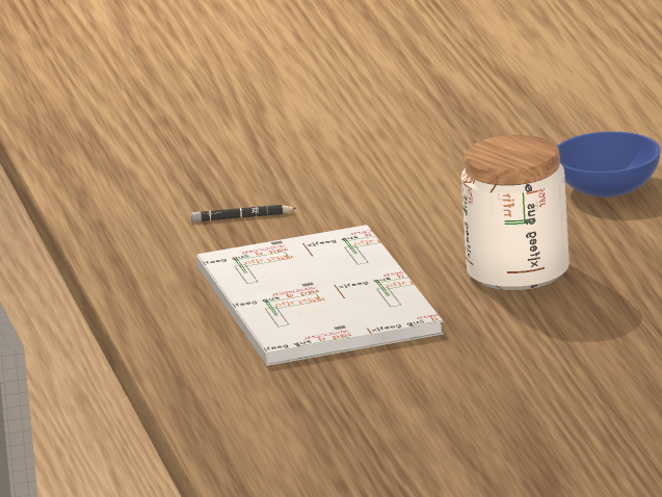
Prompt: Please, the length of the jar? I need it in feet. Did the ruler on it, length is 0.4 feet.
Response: 0.4

